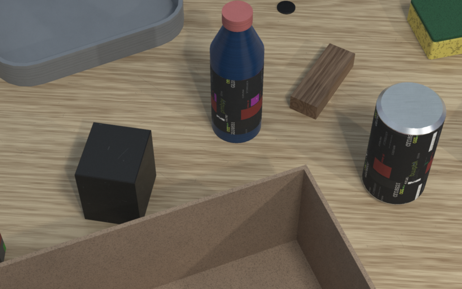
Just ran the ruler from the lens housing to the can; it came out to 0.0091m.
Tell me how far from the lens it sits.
That 0.0091m doesn't fit this picture. I'd estimate 0.816m.
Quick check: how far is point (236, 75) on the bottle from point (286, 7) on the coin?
roughly 0.247m
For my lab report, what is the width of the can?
Around 0.064m across.
